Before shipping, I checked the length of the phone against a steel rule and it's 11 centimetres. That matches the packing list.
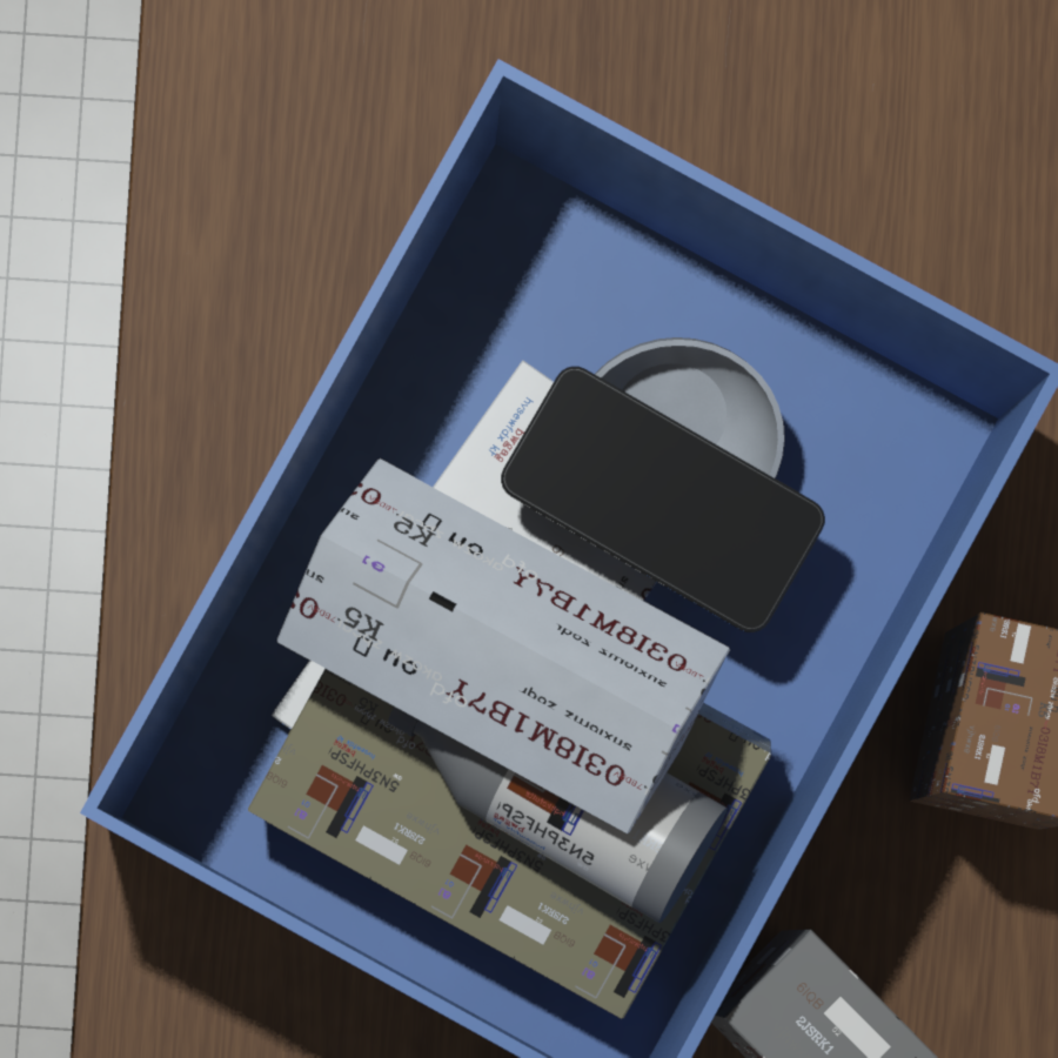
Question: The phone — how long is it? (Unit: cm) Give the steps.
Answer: Real span = 11.0 cm (given)
So the length is 11.0 cm.
